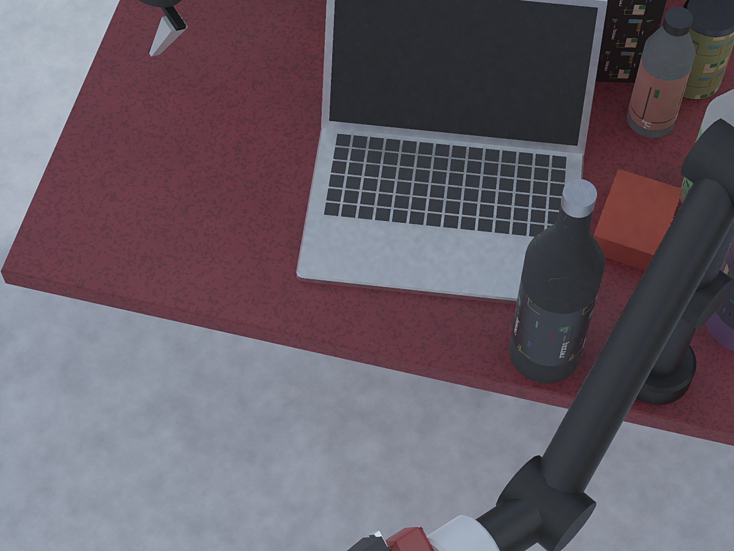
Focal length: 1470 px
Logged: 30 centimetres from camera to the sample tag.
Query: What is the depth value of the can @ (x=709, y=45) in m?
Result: 1.63
